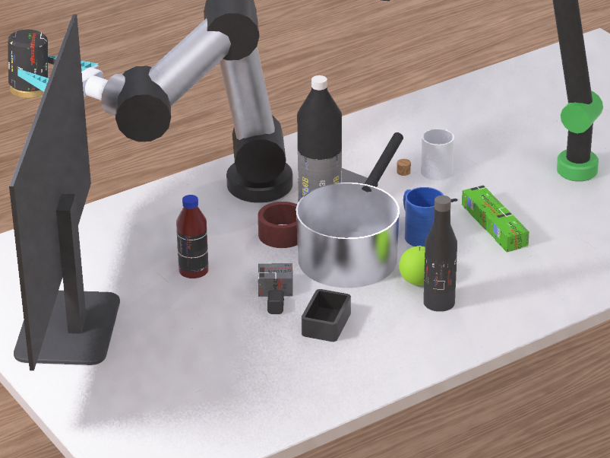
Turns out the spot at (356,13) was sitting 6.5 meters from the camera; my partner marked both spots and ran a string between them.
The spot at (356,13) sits 6.5 meters from the camera.
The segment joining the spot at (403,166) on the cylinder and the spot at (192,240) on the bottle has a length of 0.6 meters.
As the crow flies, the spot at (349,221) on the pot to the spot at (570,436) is 1.1 meters.
